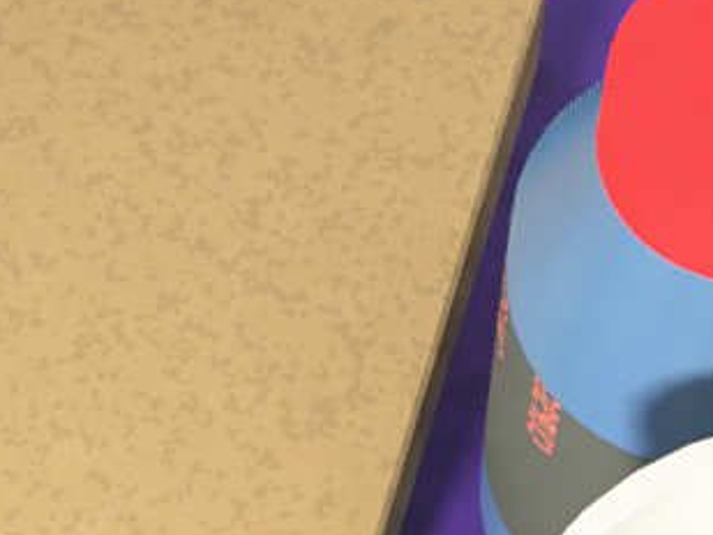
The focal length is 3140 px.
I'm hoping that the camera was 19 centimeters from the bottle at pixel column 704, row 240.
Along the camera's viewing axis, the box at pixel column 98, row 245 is 38.8 centimeters out.
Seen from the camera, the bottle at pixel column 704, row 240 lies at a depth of 30 centimeters.
